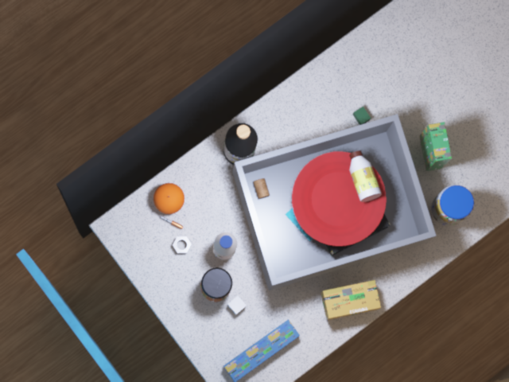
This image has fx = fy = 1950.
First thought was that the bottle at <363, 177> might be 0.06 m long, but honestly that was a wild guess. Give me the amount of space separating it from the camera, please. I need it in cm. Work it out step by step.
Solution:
True size ≈ 12.1 cm
Edge pixels: (354, 151), (371, 199)
Size in the image = sqrt((371 - 354)^2 + (199 - 151)^2) = 51 px
Depth = focal length * true size / size in the image = 1950 * 12.1 / 51 = 462.6 cm
